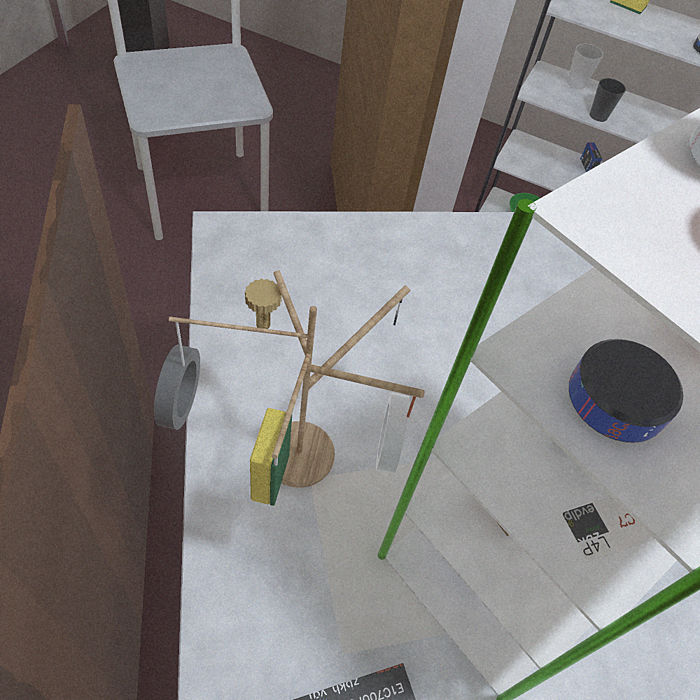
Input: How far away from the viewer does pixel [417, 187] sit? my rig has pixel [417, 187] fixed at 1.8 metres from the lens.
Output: 1.8 metres.
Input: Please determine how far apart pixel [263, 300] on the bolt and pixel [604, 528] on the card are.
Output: Around 0.412 metres.
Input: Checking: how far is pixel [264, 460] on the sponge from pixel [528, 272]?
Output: Around 0.706 metres.
